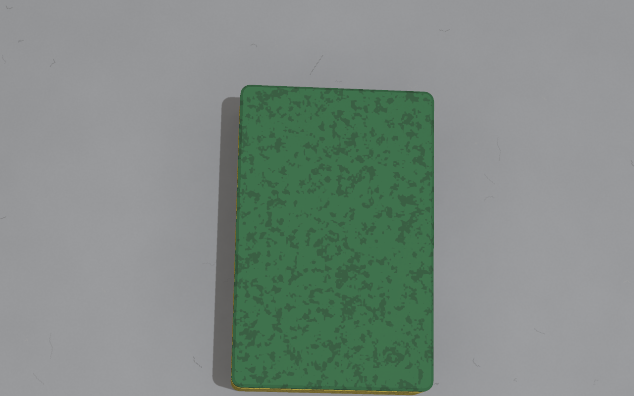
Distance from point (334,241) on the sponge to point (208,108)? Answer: approx. 7.8 centimeters
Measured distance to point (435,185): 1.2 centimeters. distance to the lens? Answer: It looks closer to 50.4 centimeters, so I'd double-check that 1.2 centimeters.
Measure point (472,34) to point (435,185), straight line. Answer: approx. 6.2 centimeters
